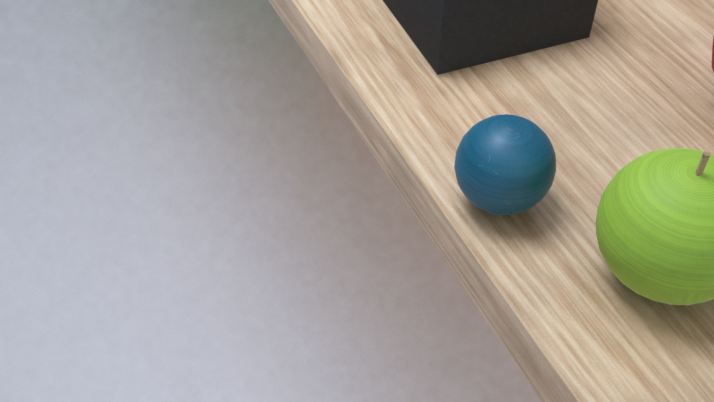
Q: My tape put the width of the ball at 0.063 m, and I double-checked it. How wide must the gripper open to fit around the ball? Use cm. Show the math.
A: Actual size = 6.3 cm (given)
There's nothing to calculate: the width is 6.3 cm.
